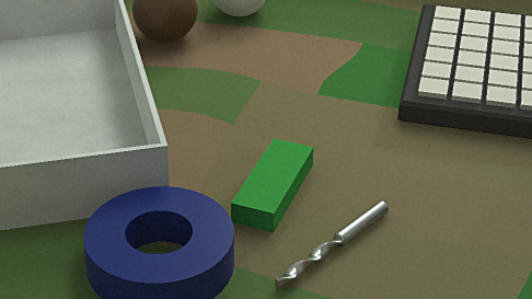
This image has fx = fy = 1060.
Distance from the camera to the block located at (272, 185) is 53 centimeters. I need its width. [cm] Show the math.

Depth = 53.0 cm (given)
Edge pixels: (251, 172), (294, 197)
Span in pixels = √((294 - 251)² + (197 - 172)²) = 50 px
Real span = depth · span in pixels / focal length = 53.0 · 50 / 1060 = 2.5 cm
